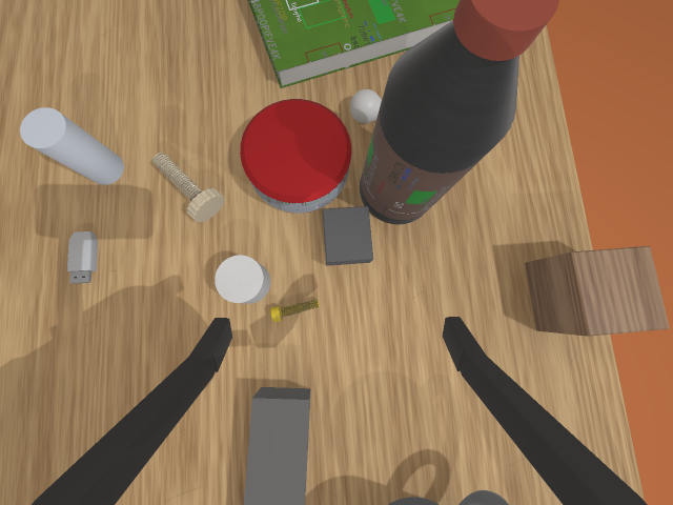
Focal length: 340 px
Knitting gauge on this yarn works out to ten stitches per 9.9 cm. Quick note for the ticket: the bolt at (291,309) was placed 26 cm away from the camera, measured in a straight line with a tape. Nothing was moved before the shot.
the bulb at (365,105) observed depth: 27 cm
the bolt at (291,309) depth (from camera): 26 cm
